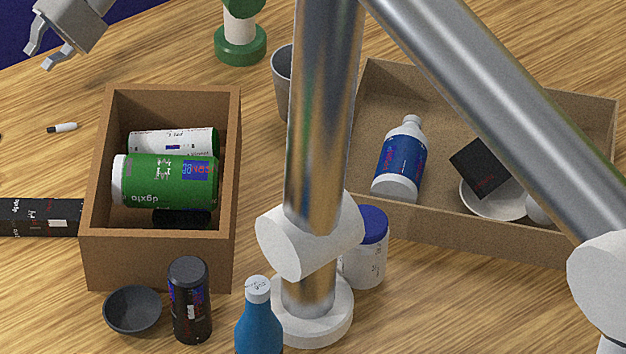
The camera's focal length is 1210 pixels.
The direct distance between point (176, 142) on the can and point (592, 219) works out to 865mm.
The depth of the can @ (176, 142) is 1772mm.
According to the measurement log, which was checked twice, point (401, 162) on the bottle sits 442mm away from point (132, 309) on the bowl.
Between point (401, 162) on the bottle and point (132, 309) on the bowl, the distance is 442mm.
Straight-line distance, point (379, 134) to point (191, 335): 488mm.
